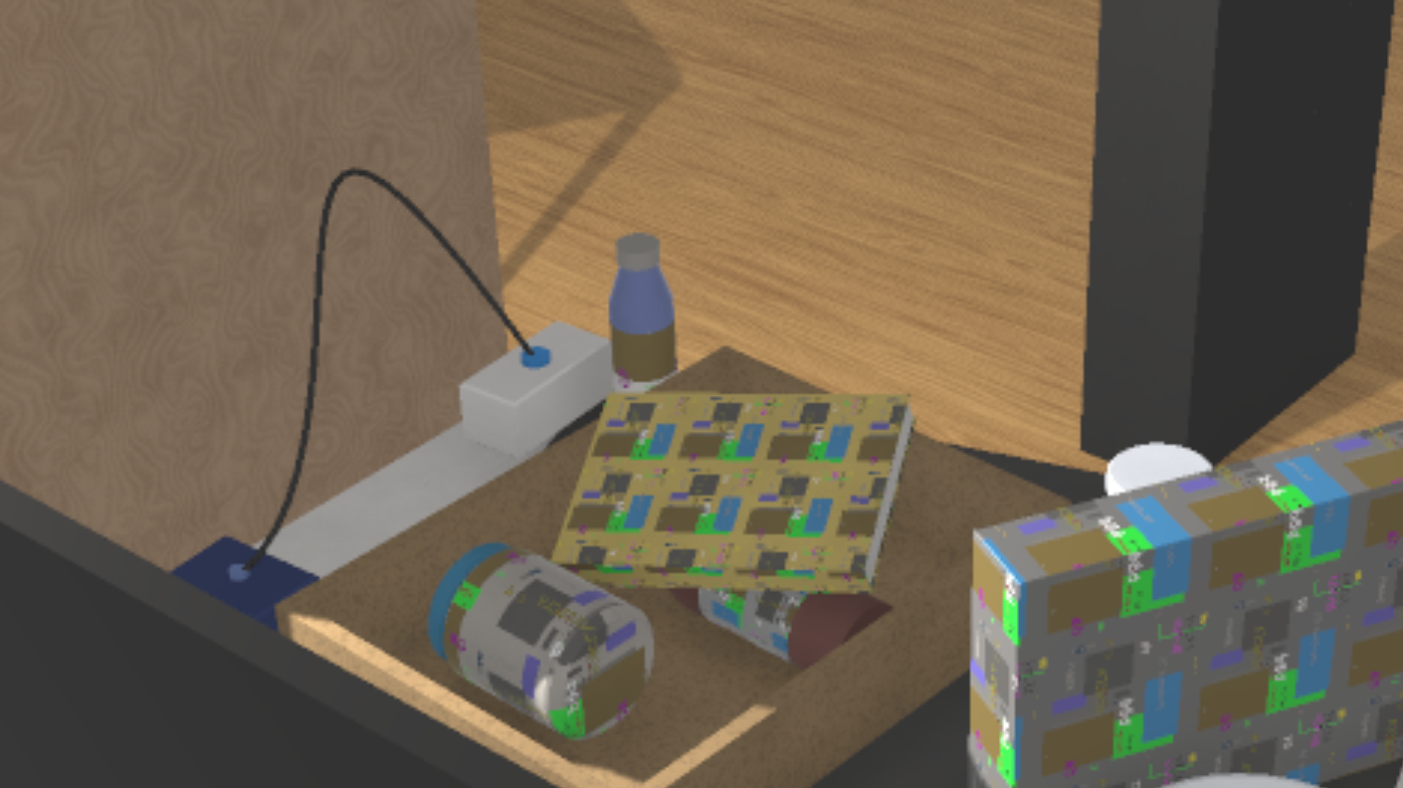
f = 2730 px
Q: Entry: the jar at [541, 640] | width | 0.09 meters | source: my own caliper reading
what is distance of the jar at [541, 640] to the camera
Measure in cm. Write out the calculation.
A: Actual size = 9.0 cm, as given
Opposite edges: (506, 700), (575, 574)
Apparent size = √((575 - 506)² + (700 - 574)²) = 144 px
Depth = focal length · actual size / apparent size = 2730 · 9.0 / 144 = 170.6 cm
